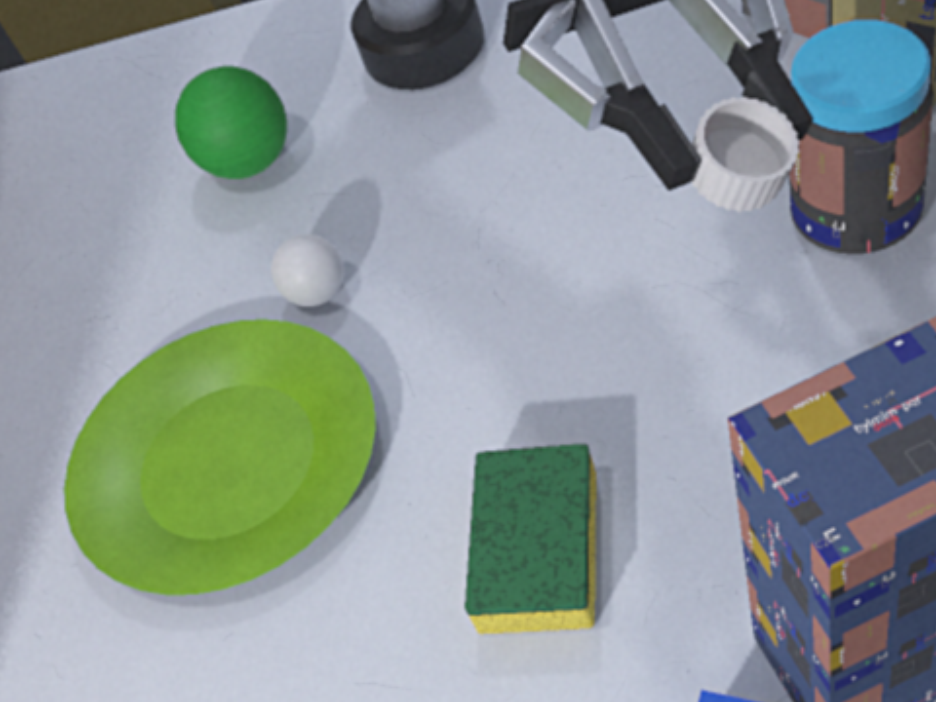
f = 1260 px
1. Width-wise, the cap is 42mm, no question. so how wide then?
It's 42mm.
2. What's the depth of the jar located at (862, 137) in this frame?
The camera is 651mm from the jar located at (862, 137).
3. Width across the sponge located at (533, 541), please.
64mm
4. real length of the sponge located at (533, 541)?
98mm.
